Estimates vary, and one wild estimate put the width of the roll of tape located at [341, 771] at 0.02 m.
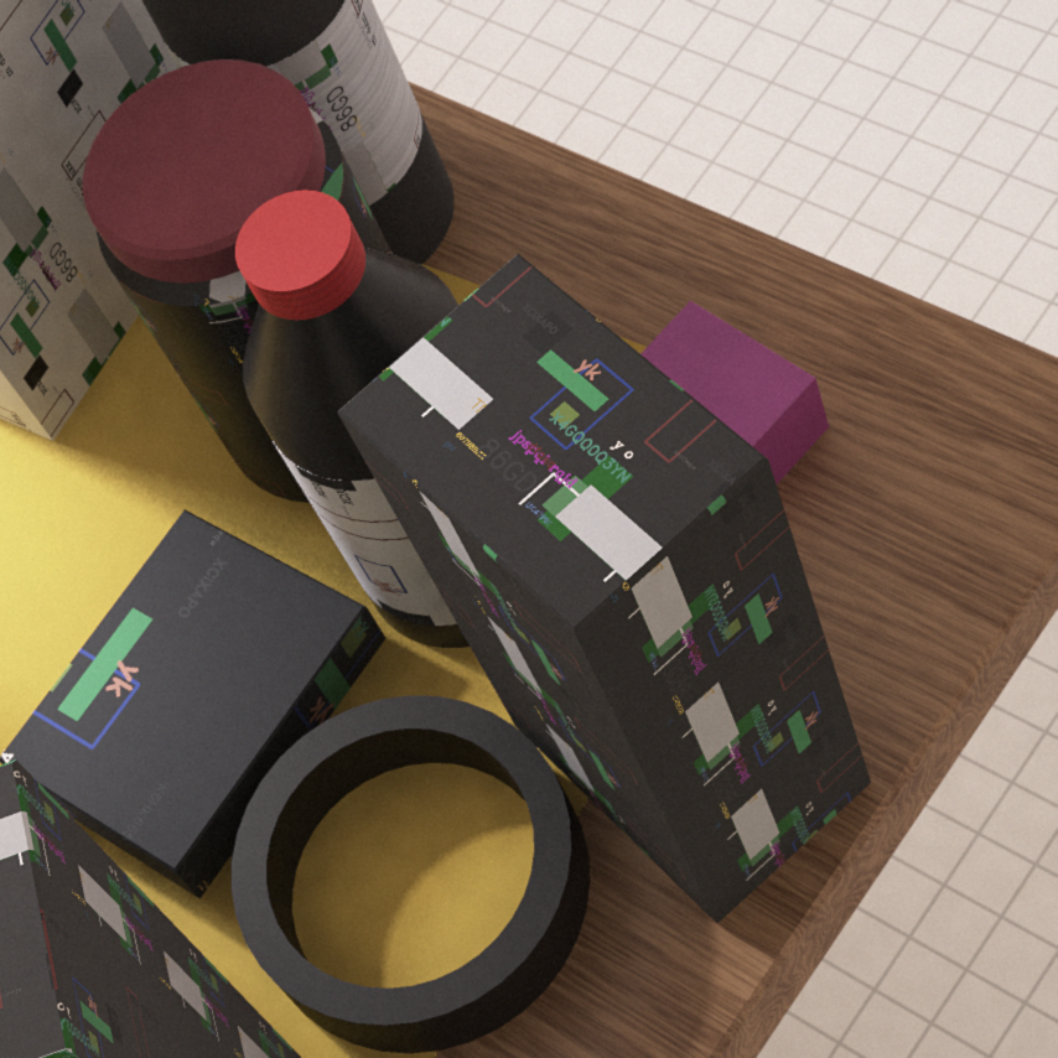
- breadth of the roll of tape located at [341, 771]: 0.09 m
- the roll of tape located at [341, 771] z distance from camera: 0.76 m
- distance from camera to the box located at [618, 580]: 0.58 m
